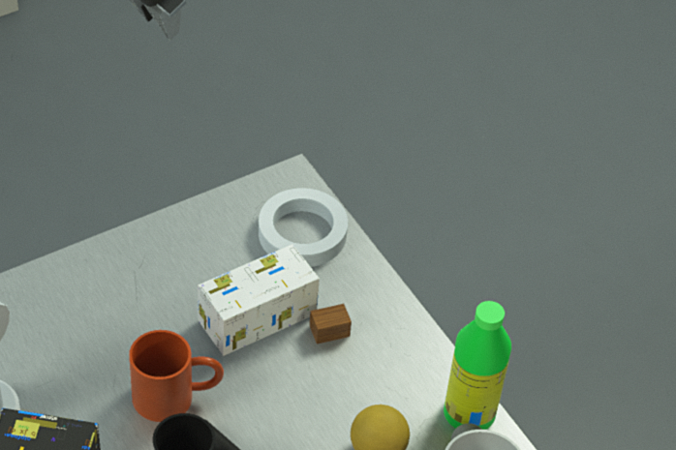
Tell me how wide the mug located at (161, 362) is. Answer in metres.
Around 0.09 metres

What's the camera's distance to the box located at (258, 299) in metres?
Around 1.93 metres

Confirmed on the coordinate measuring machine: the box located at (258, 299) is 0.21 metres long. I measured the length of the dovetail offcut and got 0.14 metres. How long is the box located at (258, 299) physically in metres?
0.21 metres

